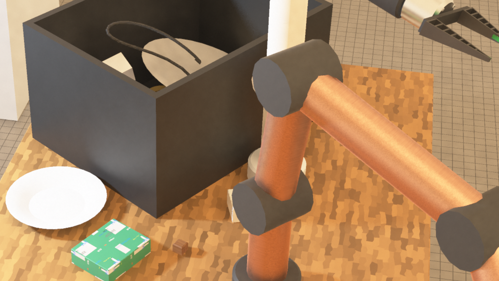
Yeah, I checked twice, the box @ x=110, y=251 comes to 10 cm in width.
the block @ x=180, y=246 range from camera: 169 cm.
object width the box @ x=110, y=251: 10 cm.
